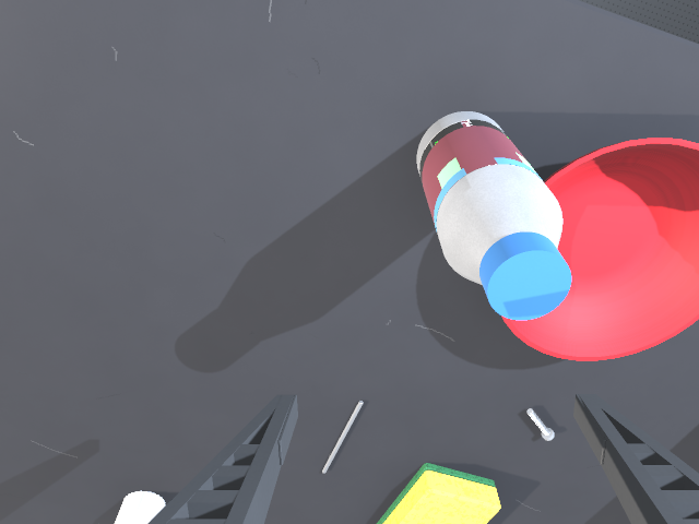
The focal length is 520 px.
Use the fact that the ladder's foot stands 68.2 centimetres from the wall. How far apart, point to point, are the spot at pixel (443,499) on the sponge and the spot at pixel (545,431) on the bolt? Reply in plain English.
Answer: The distance from the spot at pixel (443,499) on the sponge to the spot at pixel (545,431) on the bolt is 9.6 centimetres.
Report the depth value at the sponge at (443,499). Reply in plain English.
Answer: The distance from the camera to the sponge at (443,499) is 40.9 centimetres.
